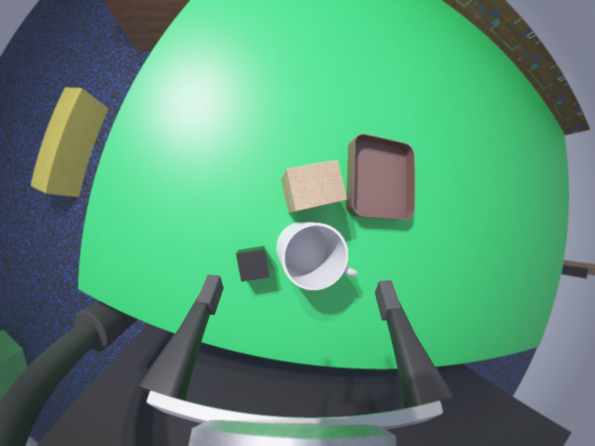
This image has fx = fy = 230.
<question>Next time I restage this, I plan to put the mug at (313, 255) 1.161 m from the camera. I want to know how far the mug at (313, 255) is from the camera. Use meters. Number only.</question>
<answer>0.377</answer>
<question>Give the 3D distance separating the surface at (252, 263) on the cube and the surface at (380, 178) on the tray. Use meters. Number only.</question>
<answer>0.262</answer>
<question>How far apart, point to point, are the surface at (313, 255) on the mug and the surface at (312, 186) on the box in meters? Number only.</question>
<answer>0.129</answer>
